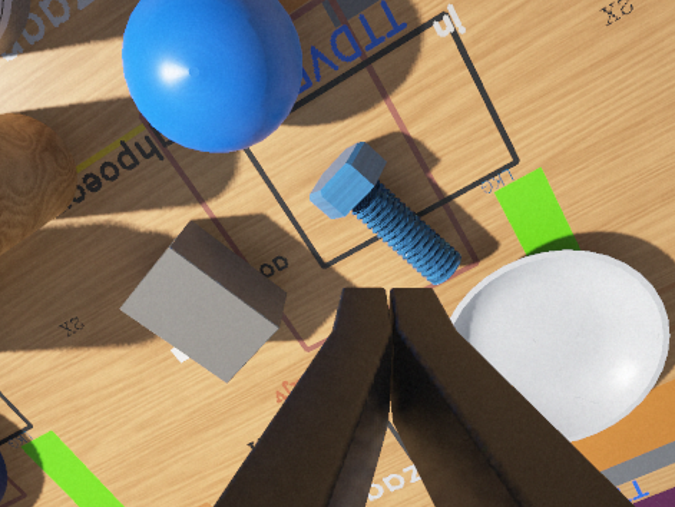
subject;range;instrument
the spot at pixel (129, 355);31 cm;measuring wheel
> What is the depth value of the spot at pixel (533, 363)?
That's 30.4 cm.
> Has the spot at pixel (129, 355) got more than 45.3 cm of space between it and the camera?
no
